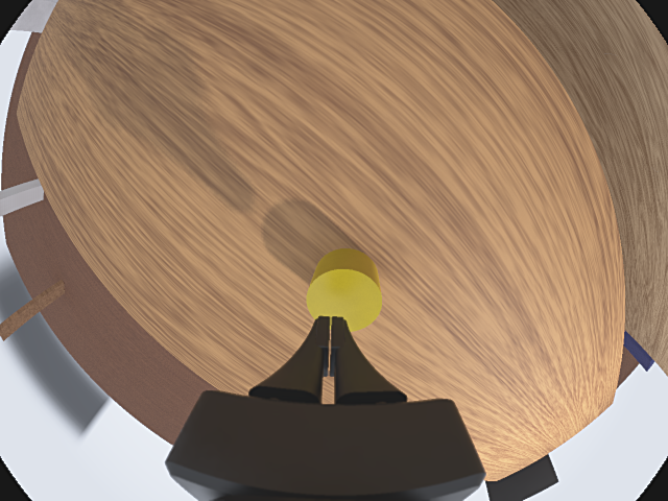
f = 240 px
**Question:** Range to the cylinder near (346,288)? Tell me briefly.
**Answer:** 16 cm or so.

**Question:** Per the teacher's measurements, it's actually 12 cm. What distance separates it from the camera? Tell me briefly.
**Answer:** That's 12 cm.

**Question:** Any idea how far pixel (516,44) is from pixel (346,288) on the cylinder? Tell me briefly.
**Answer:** Straight line: 19 cm.

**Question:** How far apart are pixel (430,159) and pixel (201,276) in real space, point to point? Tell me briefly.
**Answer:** I get 17 cm.

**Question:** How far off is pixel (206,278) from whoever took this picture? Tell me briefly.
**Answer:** The camera is 16 cm from pixel (206,278).

